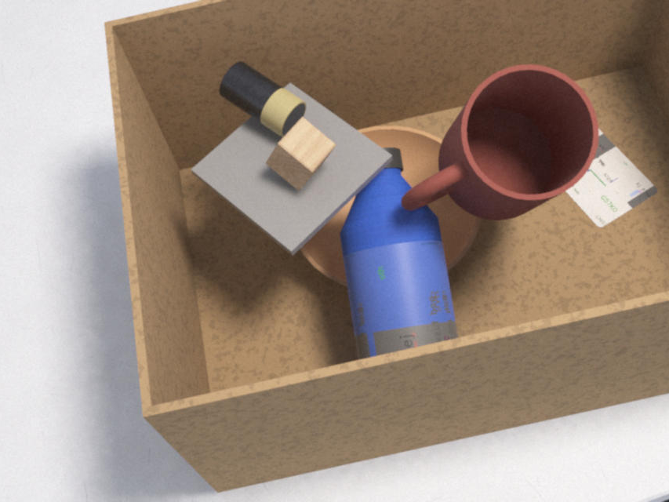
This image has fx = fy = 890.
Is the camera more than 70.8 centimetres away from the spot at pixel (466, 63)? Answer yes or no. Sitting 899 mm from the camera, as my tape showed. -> Yes
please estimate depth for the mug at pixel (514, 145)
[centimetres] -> 78.7 centimetres
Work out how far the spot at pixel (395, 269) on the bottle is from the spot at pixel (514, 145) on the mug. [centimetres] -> 16.2 centimetres
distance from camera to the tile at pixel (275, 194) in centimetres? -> 74.6 centimetres
